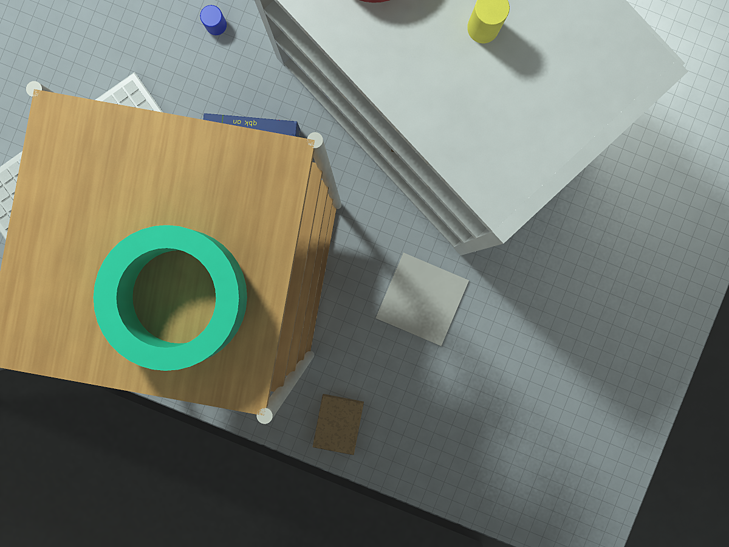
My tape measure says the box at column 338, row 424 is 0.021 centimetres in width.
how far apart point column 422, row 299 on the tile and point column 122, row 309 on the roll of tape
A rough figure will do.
~70 centimetres
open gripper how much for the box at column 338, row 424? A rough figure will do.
It looks closer to 6 centimetres, so I'd double-check that 0.021 centimetres.
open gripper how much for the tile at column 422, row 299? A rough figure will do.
~11 centimetres
